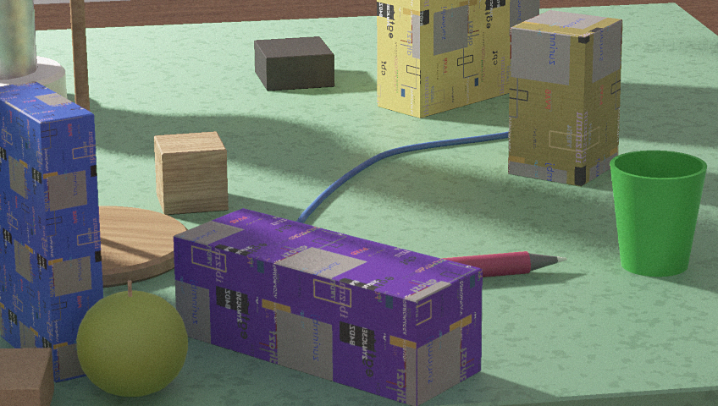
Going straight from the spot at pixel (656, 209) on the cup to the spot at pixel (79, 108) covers 0.4 meters.
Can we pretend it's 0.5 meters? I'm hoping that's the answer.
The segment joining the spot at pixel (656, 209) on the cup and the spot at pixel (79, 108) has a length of 0.4 meters.
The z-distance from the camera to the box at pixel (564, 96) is 1.7 meters.
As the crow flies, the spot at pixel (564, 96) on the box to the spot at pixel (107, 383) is 0.6 meters.
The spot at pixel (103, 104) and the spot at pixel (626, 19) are 0.6 meters apart.
